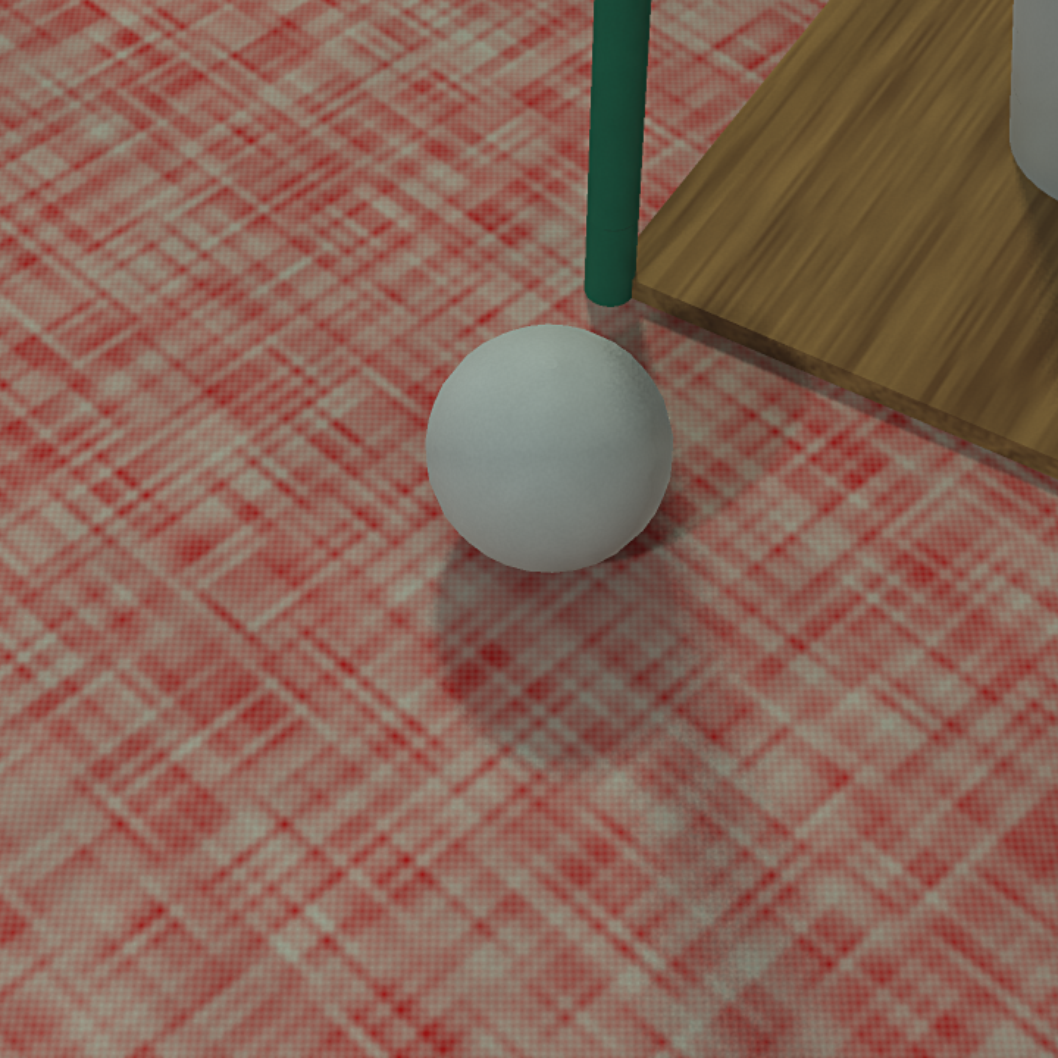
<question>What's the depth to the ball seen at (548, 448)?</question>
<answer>52.3cm.</answer>
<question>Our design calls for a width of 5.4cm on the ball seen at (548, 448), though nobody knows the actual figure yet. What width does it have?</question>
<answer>5.5cm.</answer>
